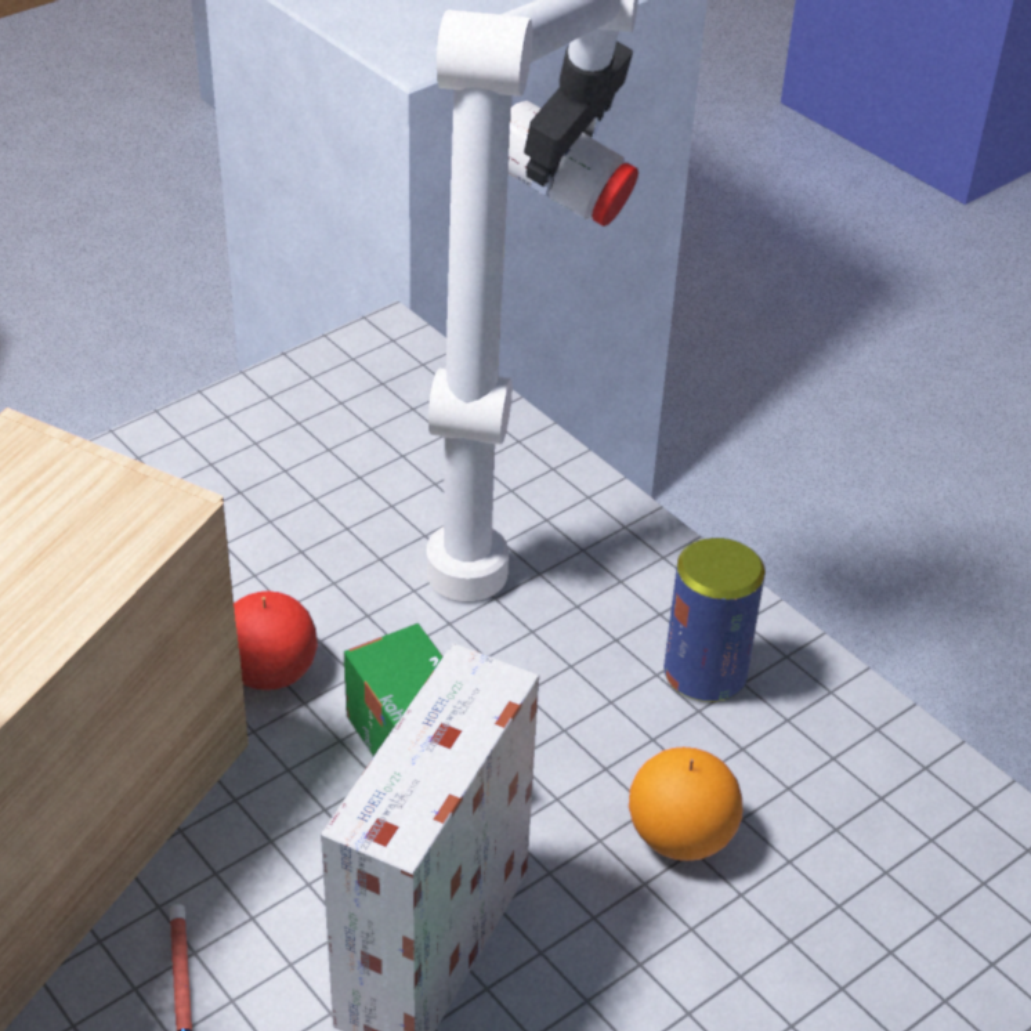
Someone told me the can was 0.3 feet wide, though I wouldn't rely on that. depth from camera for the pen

4.1 feet.

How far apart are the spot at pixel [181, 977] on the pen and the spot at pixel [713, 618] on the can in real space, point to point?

1.5 feet.

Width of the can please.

0.2 feet.

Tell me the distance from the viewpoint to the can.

4.5 feet.

